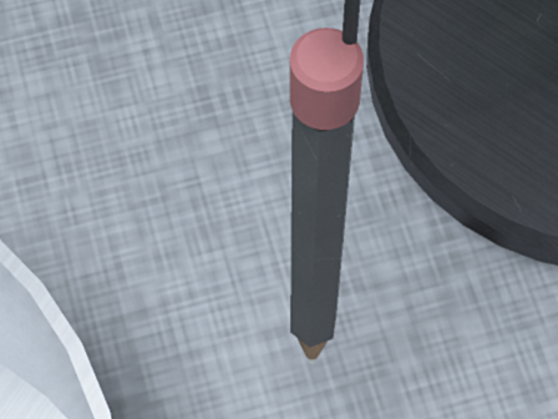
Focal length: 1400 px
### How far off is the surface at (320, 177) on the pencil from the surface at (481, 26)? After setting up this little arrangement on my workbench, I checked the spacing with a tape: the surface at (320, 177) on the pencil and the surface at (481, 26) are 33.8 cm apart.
33.8 cm

